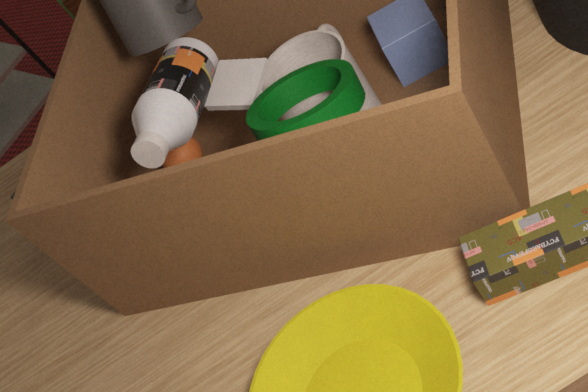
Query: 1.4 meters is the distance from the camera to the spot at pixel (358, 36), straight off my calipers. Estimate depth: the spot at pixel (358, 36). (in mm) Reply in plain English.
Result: The camera sees the spot at pixel (358, 36) at a depth of 1400mm.
